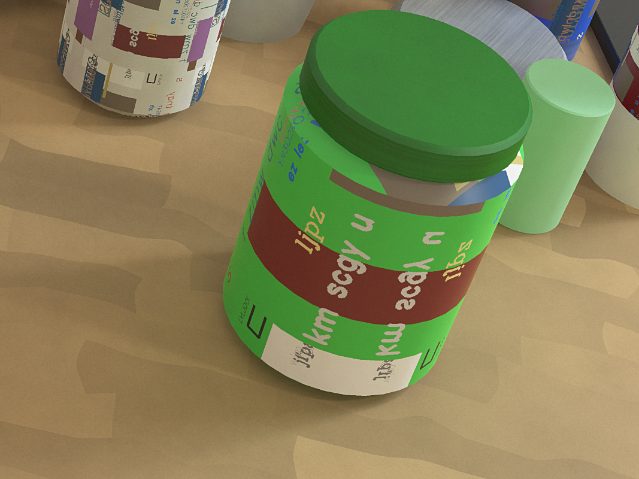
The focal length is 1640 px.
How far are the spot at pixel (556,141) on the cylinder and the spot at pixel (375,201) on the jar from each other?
approx 15.6 centimeters
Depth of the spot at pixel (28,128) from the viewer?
65.1 centimeters, roughly.
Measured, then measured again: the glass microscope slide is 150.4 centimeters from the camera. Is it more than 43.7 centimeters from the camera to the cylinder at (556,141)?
yep
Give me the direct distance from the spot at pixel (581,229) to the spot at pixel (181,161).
It's about 17.4 centimeters.
